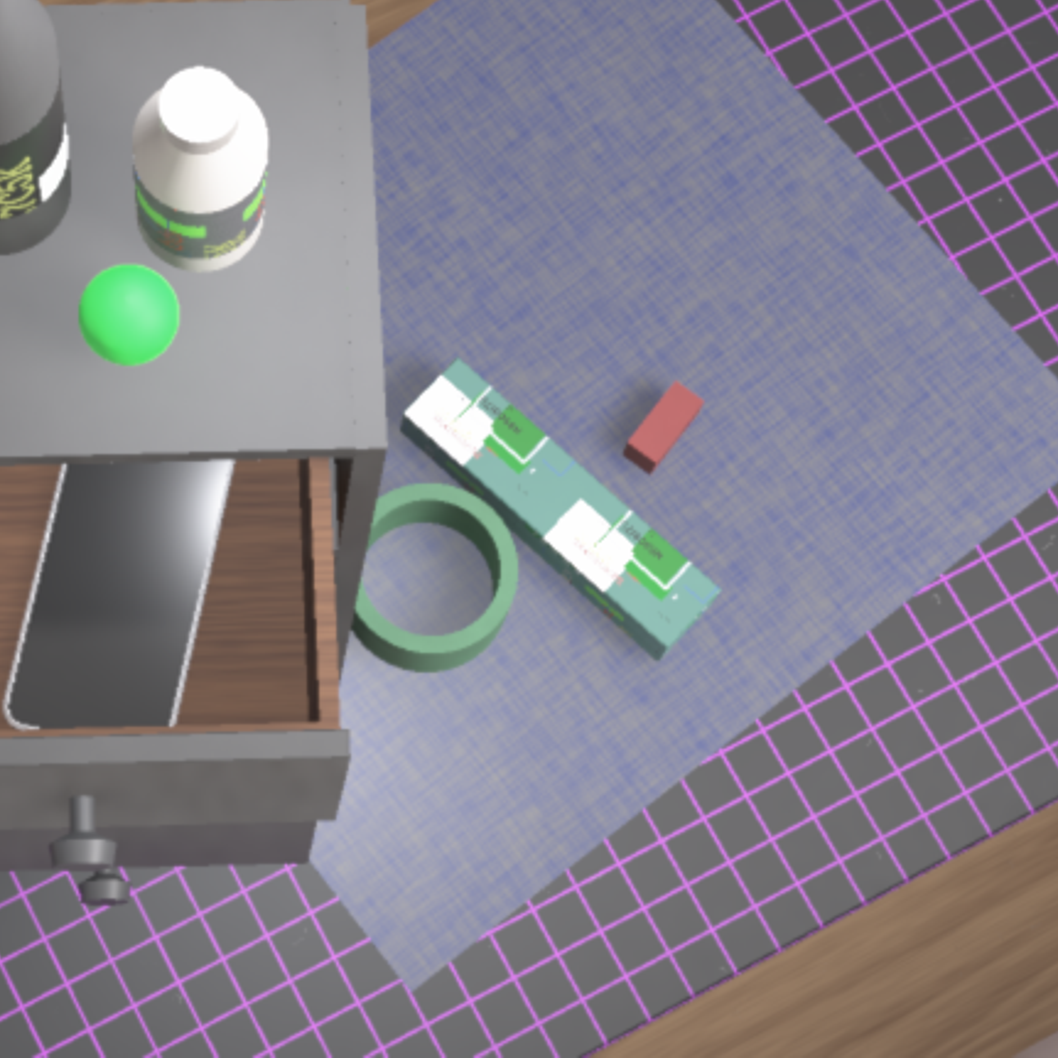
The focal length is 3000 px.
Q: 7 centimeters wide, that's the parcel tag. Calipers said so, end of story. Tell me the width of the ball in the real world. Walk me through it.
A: Depth: about 117.3 cm
Edges: (79, 315), (177, 315)
Span in pixels = 177 - 79 = 98 px
Actual span = depth * span in pixels / focal length = 117.3 * 98 / 3000 = 3.8 cm
